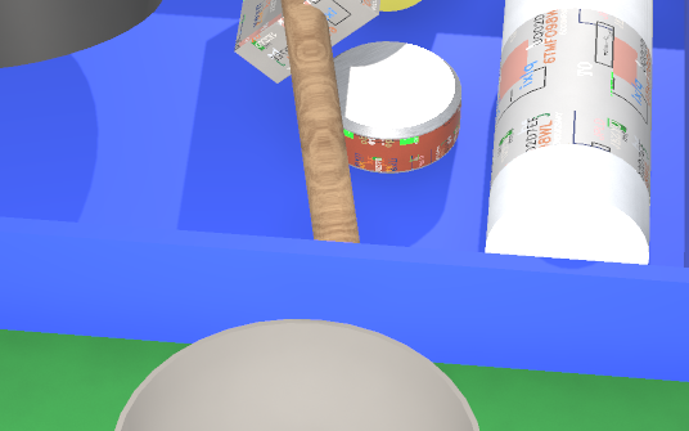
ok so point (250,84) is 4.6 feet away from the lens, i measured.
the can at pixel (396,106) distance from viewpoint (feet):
4.4
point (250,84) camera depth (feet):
4.6
